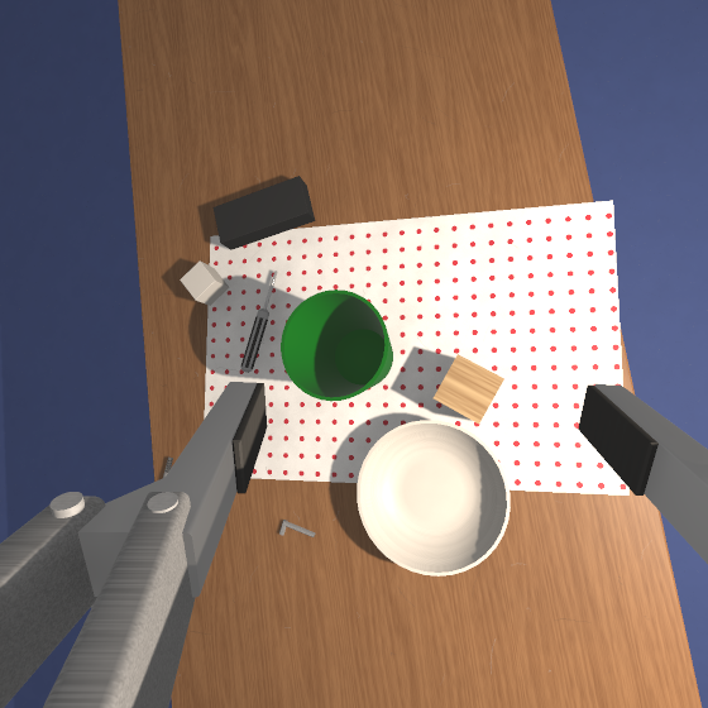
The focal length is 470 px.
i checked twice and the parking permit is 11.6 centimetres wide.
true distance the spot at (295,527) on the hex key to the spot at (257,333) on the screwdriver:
20.6 centimetres.
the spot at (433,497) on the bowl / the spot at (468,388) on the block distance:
11.6 centimetres.
